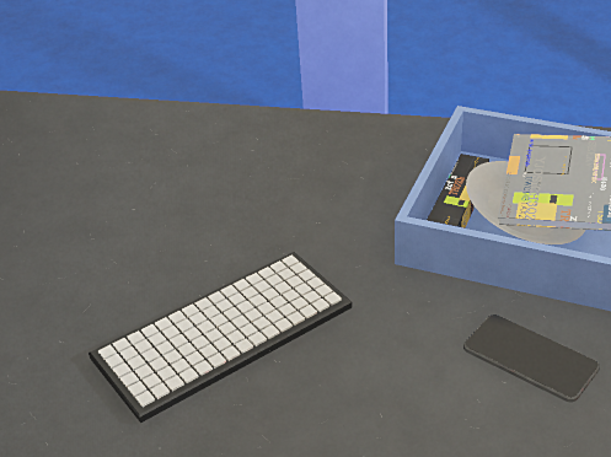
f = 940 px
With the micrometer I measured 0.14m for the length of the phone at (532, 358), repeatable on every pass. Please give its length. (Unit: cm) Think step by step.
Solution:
Real size = 14.0 cm (from the question)
No estimate is needed, so the answer is 14.0 cm.
